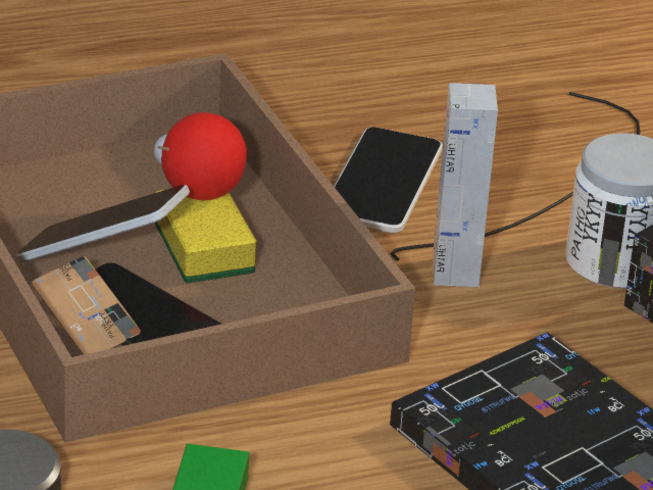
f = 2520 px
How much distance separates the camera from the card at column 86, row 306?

About 2.08m

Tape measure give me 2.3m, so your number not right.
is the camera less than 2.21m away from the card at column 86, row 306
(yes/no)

No

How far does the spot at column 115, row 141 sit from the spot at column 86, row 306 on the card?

About 0.32m

